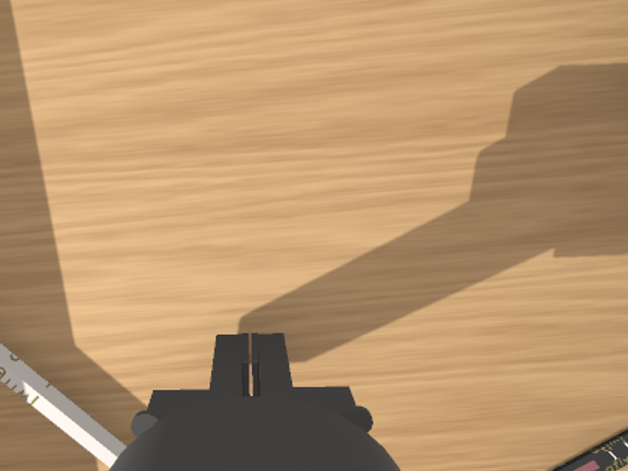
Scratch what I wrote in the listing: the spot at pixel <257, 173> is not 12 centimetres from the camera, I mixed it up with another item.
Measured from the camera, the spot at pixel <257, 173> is 14.6 centimetres away.
